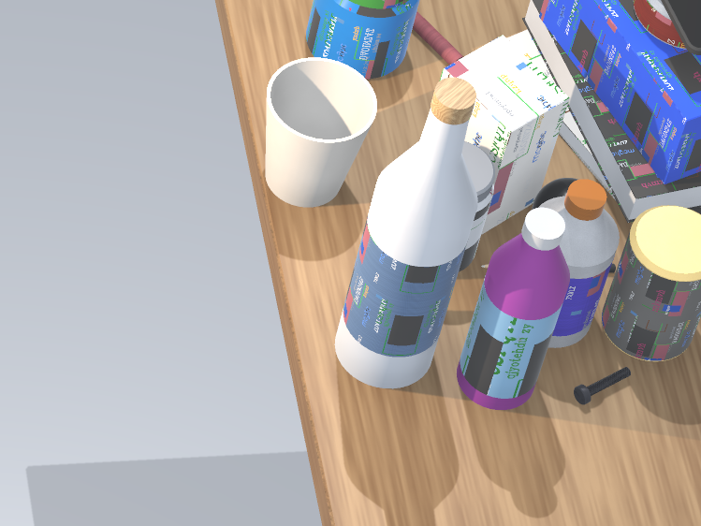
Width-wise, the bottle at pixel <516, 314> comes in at 0.2 ft.
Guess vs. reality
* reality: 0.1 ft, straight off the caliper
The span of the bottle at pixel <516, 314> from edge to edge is 0.1 ft.
